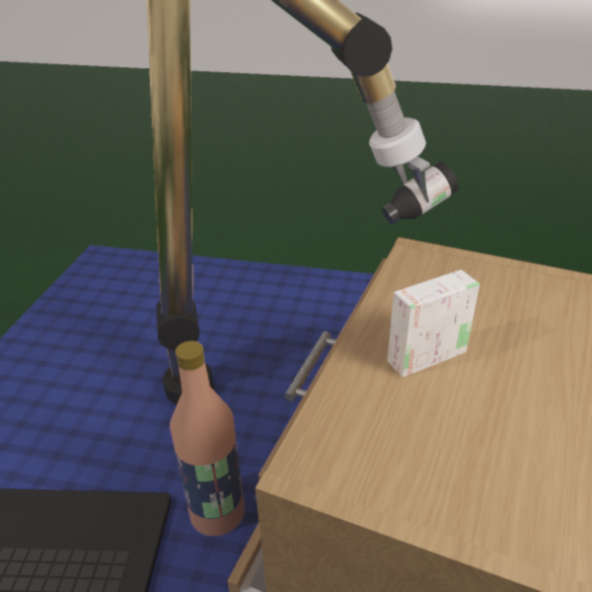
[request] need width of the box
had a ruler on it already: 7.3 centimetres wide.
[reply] 7.3 centimetres
